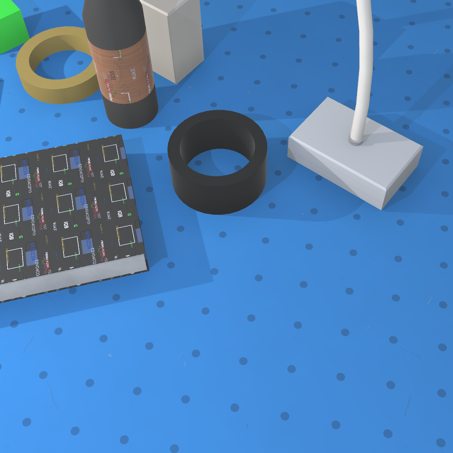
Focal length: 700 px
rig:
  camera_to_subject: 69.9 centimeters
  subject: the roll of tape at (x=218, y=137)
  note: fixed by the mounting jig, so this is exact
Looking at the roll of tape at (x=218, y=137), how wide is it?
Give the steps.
Depth = 69.9 cm, as given
Edges: (169, 162), (266, 162)
Size in pixels = 266 - 169 = 97 px
Actual size = depth * size in pixels / focal length = 69.9 * 97 / 700 = 9.7 cm
